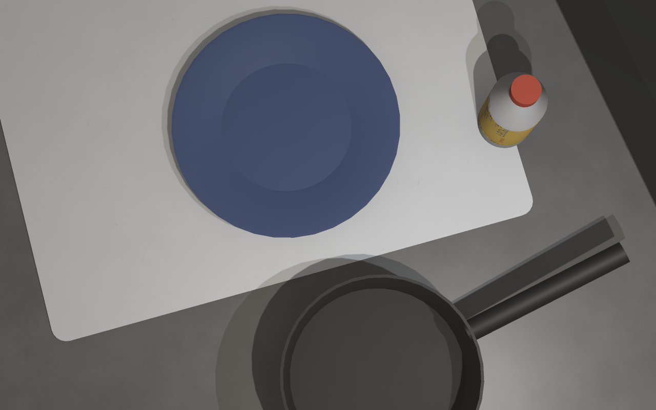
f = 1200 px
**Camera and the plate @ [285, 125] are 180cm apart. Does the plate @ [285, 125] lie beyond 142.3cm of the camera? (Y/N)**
Y

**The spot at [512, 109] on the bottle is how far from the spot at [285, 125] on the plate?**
Approx. 35.8cm

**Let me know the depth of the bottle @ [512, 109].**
Approx. 163.1cm

